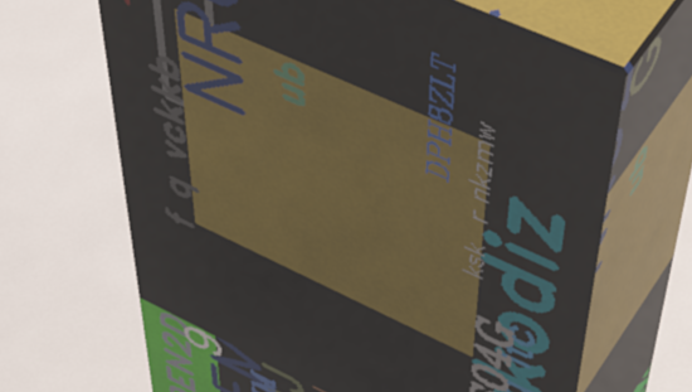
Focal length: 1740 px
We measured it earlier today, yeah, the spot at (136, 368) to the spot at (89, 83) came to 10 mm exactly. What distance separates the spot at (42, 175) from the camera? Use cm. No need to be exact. 45 cm
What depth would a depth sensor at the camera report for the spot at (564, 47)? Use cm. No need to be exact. 23 cm
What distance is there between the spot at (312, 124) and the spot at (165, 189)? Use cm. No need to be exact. 5 cm
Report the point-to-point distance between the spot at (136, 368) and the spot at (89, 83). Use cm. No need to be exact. Roughly 10 cm. The 10 mm figure must have the wrong number or unit.
